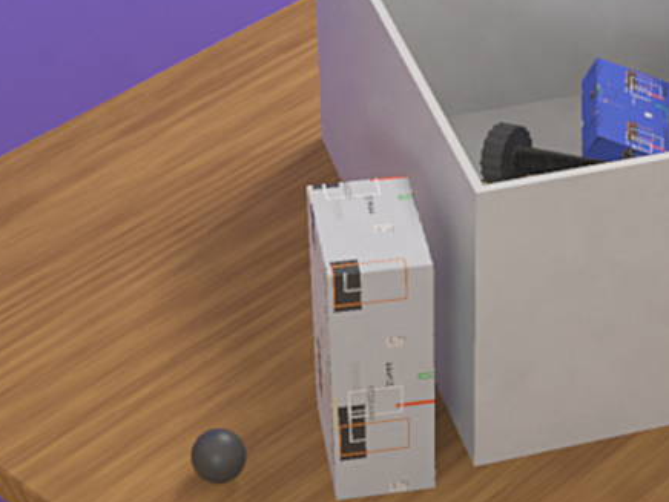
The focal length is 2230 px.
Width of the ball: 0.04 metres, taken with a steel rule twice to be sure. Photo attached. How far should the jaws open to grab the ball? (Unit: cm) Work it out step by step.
Physical size ≈ 4.0 cm (from the question)
There's nothing to calculate: the width is 4.0 cm.
